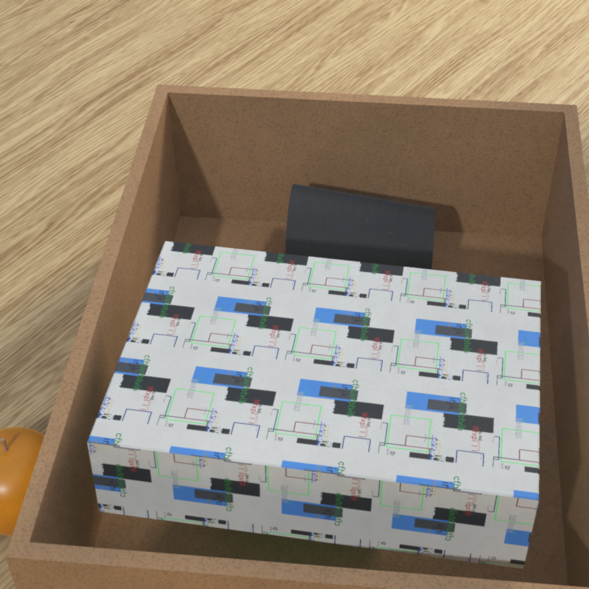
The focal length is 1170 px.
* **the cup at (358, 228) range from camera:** 80.7 cm.
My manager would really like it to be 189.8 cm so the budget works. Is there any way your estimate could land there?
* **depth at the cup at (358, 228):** 80.7 cm.
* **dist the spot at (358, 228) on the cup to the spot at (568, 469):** 22 cm.
